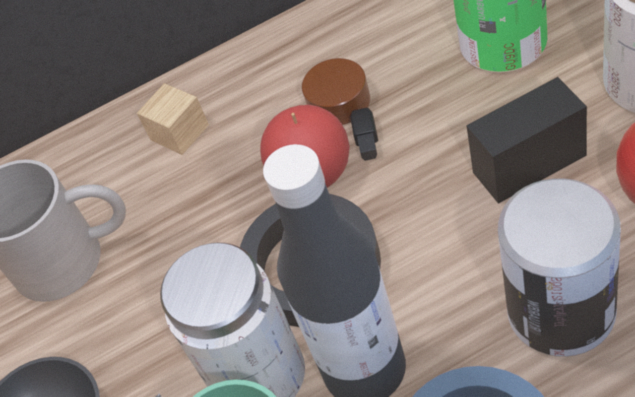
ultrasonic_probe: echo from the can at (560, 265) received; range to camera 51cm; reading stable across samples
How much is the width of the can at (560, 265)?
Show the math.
Depth = 51.0 cm, as given
Edges: (502, 267), (618, 267)
Size in pixels = 618 - 502 = 116 px
Focal length ≈ 1030 px
True size = depth * size in pixels / focal length = 51.0 * 116 / 1030 = 5.7 cm
